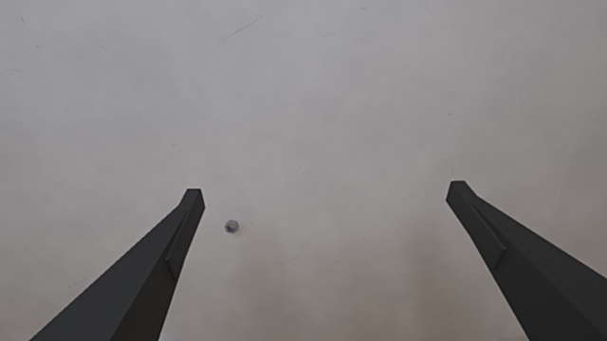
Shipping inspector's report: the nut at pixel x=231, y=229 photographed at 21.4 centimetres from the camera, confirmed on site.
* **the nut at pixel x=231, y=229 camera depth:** 21.4 centimetres
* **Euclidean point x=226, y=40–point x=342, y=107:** 7.2 centimetres
